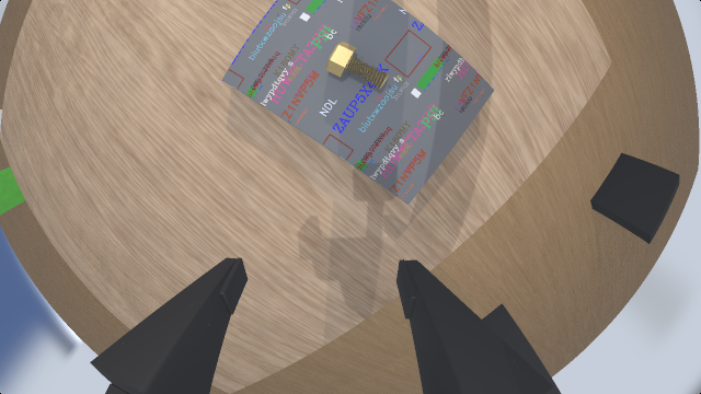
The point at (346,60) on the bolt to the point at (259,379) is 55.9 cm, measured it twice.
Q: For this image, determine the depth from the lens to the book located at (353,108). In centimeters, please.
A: about 20.9 cm
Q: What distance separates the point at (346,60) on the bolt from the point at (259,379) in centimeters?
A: 55.9 cm
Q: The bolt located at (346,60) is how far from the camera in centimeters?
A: about 17.2 cm
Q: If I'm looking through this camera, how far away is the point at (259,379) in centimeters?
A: about 39.3 cm
